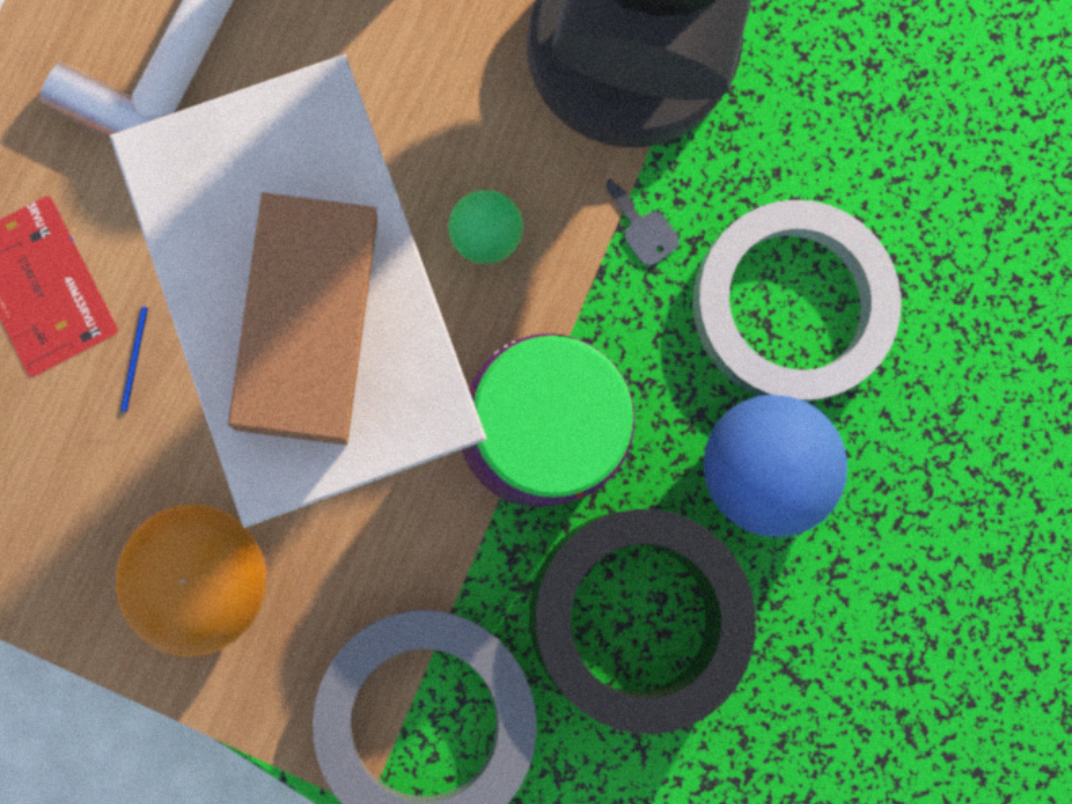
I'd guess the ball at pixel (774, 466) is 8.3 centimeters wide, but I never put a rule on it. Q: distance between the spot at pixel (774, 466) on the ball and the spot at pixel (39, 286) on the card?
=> approx. 40.1 centimeters
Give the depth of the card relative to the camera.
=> approx. 102.2 centimeters
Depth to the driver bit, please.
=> approx. 101.3 centimeters
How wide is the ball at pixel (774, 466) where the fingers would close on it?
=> approx. 7.1 centimeters
